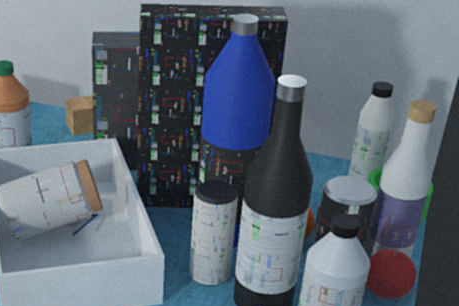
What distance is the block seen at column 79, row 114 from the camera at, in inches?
Around 53.6 inches.

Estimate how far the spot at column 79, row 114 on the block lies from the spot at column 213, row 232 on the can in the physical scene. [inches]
Around 17.8 inches.

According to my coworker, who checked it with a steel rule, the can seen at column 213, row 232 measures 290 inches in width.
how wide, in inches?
290 inches can't be right. It looks like about 2.1 inches.

